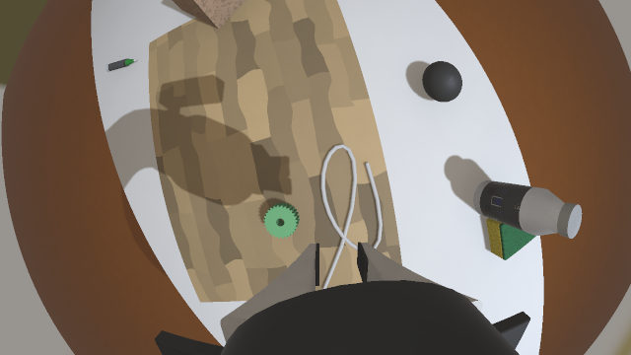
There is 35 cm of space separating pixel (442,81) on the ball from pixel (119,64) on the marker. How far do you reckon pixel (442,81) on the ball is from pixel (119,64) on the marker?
35 cm
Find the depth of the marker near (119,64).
18.7 cm
